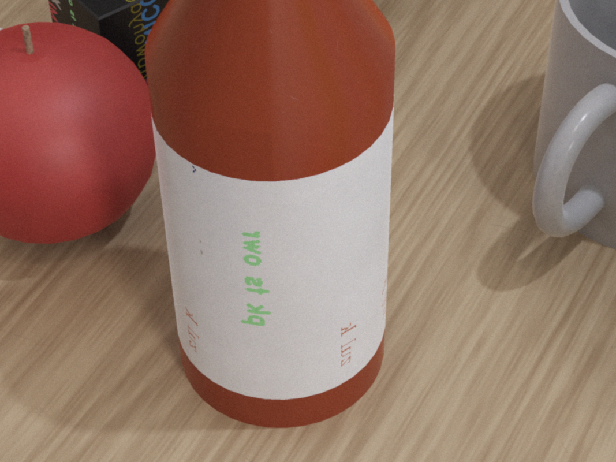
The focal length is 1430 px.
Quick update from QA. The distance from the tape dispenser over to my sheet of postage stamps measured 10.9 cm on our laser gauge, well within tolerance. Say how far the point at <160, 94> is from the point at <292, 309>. approximately 7.8 cm
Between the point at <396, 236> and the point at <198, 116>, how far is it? approximately 16.1 cm
